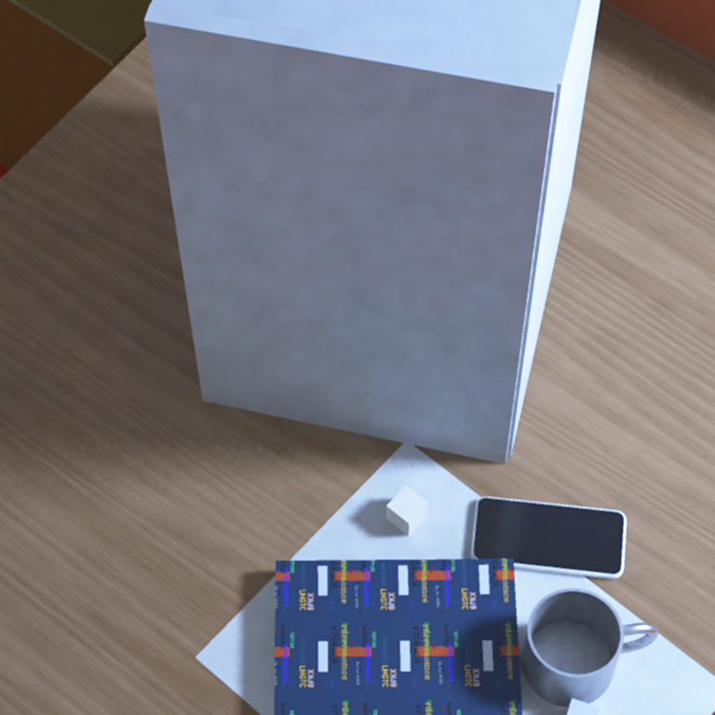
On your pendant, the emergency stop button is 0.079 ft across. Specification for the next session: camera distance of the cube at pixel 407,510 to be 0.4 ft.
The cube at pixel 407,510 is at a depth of 6.3 ft.
